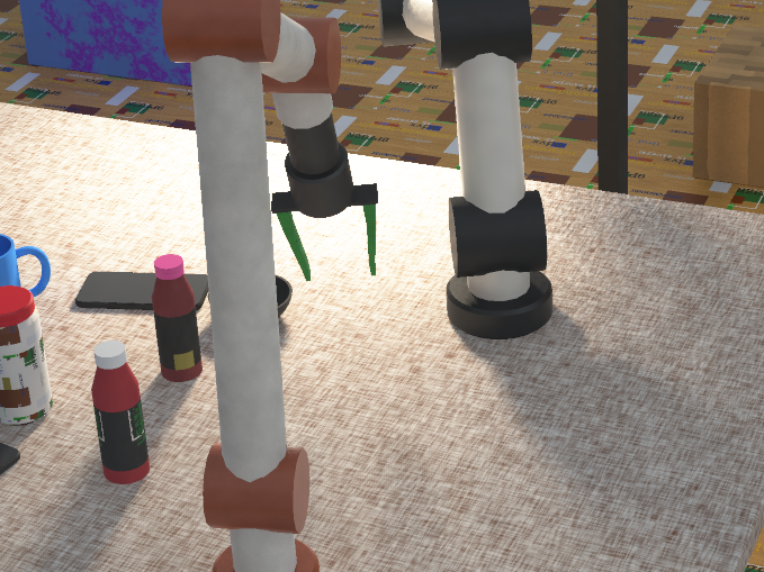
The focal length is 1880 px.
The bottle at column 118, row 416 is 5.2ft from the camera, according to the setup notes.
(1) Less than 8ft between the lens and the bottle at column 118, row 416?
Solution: Yes.
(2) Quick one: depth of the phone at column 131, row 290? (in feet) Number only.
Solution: 6.2
